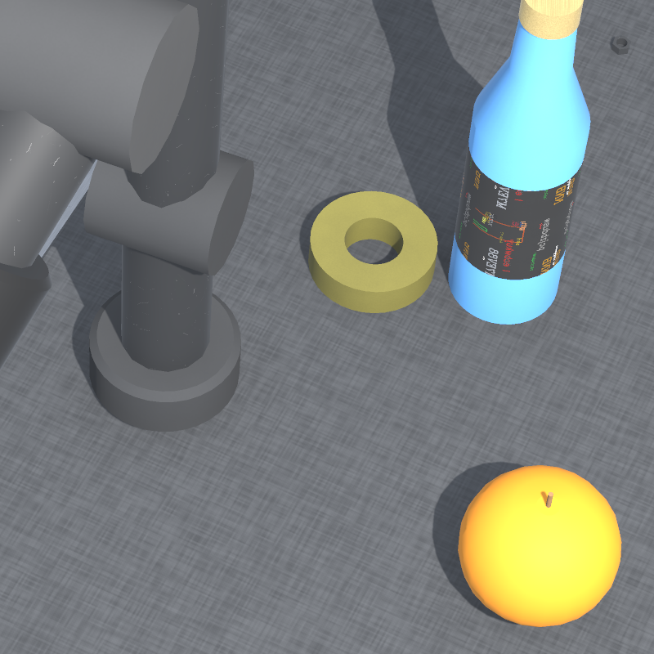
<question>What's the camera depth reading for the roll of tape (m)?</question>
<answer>1.65</answer>
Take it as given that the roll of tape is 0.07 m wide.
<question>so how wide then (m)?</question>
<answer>0.07</answer>
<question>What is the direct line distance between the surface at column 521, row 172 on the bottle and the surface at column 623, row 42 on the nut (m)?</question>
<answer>0.26</answer>
